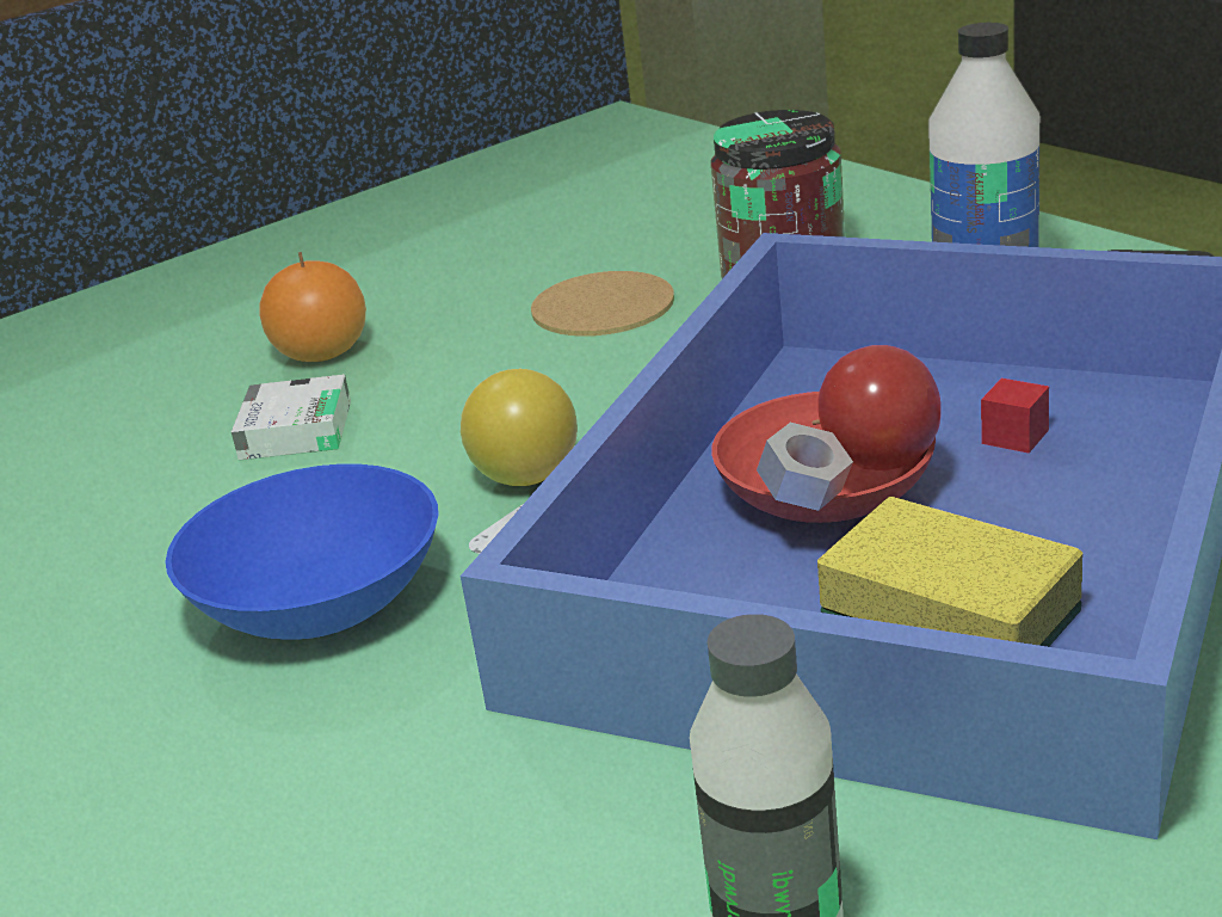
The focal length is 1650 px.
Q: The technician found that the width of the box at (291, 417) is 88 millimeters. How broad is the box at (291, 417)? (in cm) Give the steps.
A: Real size = 8.8 cm (given)
So the width is 8.8 cm.
